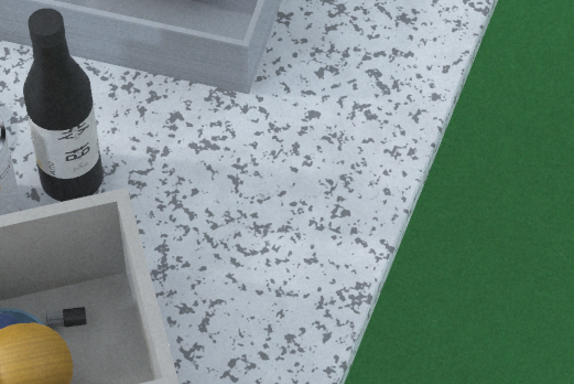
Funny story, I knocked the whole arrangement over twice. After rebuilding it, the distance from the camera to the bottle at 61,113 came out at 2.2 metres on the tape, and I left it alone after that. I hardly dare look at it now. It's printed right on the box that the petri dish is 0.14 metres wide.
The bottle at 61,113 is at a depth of 2.2 metres.
